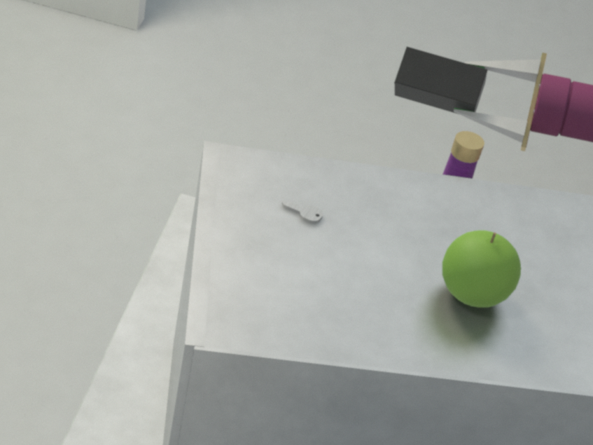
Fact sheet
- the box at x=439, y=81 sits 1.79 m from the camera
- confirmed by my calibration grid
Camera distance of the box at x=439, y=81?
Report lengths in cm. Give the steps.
Distance = 179.0 cm, as given
So the depth is 179.0 cm.
